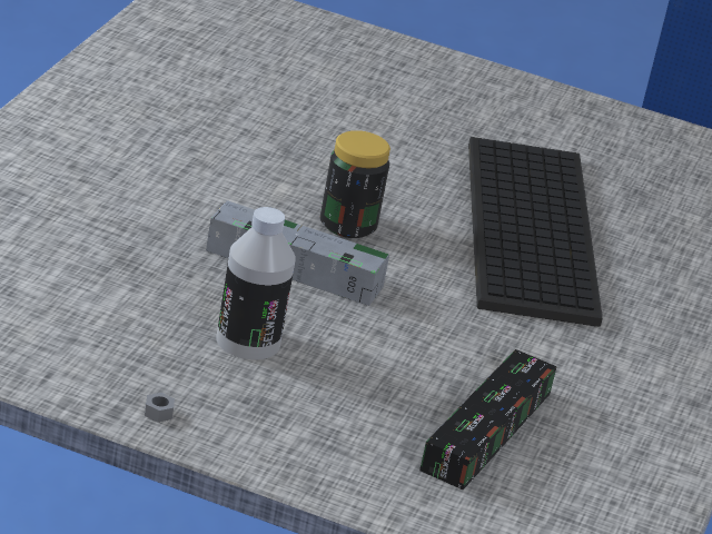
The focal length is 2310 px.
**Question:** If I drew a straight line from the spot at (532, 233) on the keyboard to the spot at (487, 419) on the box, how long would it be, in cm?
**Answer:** 40 centimeters

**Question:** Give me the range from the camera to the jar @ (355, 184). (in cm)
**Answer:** 243 centimeters

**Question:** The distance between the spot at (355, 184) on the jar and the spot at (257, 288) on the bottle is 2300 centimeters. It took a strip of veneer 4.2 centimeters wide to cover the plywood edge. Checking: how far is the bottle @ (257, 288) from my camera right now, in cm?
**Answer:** 220 centimeters

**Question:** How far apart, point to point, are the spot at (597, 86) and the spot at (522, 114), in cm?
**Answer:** 210 centimeters

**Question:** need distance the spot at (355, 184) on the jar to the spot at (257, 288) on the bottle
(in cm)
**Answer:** About 27 centimeters, going by the photo. Is 2300 centimeters a typo?

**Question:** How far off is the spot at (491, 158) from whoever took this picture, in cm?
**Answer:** 264 centimeters

